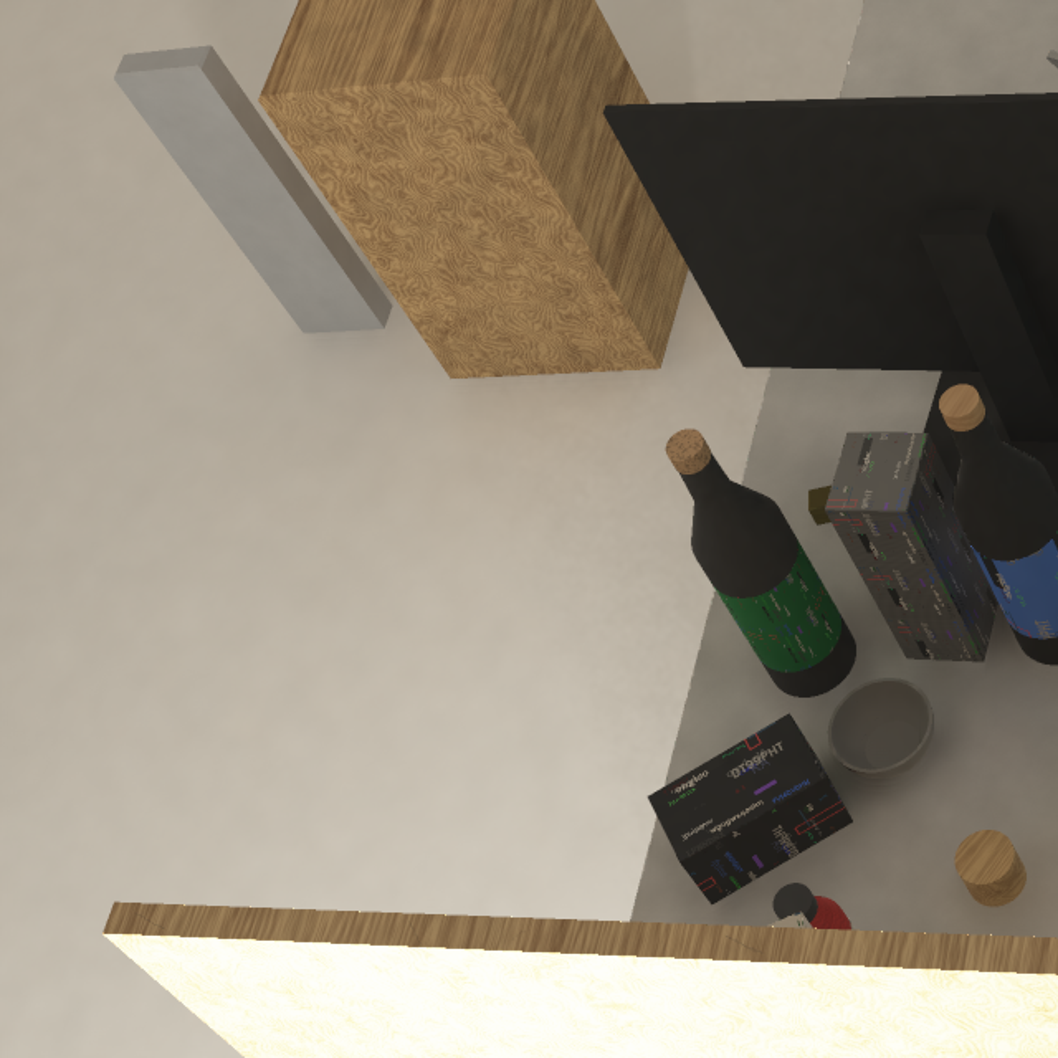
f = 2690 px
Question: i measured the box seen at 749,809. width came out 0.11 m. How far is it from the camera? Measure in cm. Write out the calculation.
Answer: True span ≈ 11.0 cm (your figure)
Opposite edges: (676, 852), (823, 766)
Span in pixels = √((823 − 676)² + (852 − 766)²) = 170 px
Distance = focal length × true span / span in pixels = 2690 × 11.0 / 170 = 174.1 cm
